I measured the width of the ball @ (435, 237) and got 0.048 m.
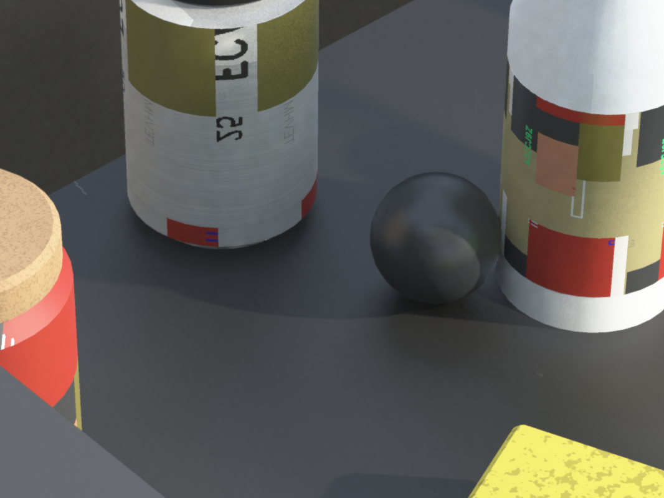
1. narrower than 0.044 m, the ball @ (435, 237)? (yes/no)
No
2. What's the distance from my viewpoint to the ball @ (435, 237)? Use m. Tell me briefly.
The ball @ (435, 237) is at a depth of 1.167 m.
